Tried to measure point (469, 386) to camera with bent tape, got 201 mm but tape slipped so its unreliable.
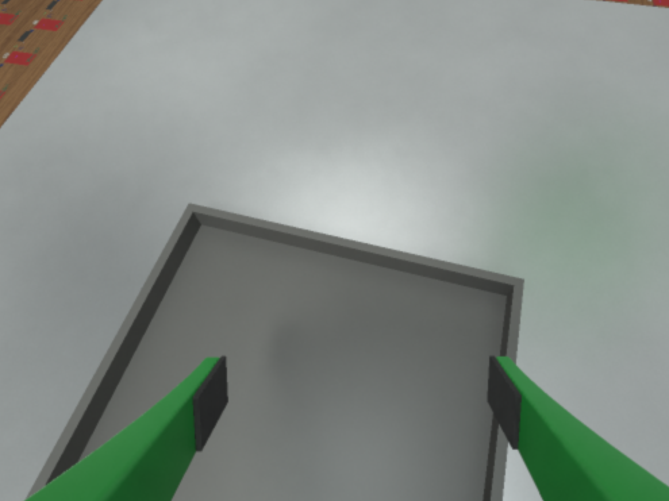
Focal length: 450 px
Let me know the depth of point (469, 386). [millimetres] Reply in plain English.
About 162 mm.
